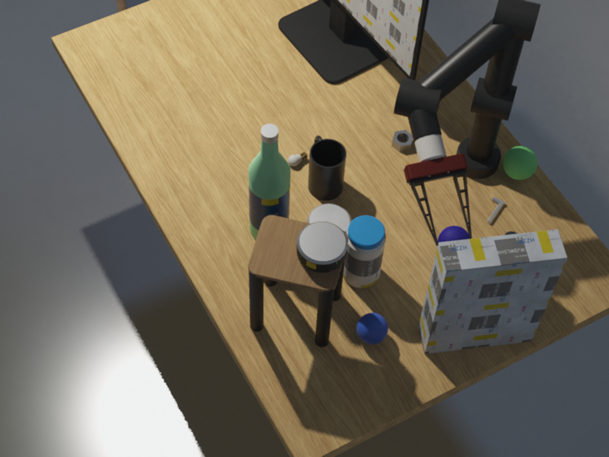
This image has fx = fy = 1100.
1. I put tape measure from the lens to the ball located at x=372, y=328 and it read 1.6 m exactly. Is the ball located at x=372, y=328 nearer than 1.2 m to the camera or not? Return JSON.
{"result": false}
